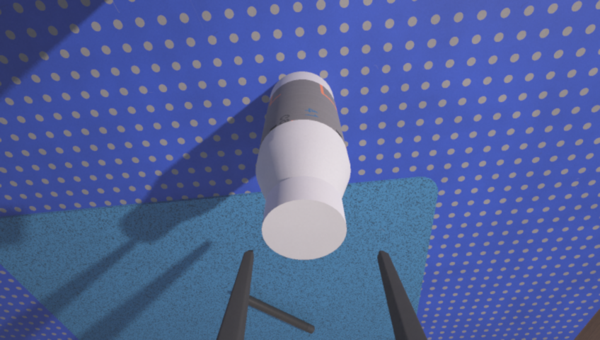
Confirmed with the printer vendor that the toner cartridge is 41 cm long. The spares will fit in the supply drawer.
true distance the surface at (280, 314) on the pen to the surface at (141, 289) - 14.6 cm
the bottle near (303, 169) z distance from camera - 11.5 cm
